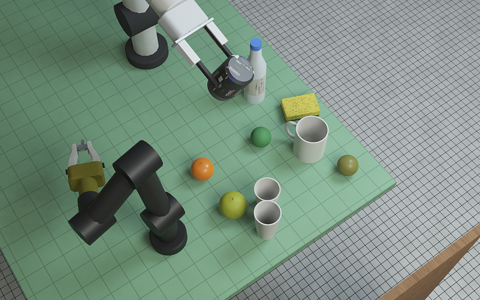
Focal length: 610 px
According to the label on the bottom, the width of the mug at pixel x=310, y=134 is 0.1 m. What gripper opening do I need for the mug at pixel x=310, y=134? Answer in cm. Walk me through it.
Physical size = 10.0 cm (from the question)
There's nothing to calculate: the width is 10.0 cm.
